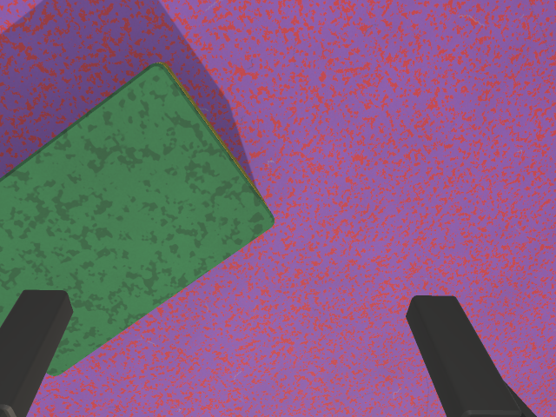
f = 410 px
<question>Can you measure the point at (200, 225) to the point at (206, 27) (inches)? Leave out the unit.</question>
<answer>3.2</answer>
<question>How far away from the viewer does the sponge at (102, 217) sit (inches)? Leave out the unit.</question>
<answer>5.7</answer>
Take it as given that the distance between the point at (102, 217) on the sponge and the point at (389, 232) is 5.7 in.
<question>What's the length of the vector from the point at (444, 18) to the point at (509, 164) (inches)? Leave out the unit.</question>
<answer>3.3</answer>
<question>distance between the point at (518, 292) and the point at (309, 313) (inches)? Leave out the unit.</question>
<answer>5</answer>
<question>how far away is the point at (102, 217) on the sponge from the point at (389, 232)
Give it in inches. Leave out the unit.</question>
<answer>5.7</answer>
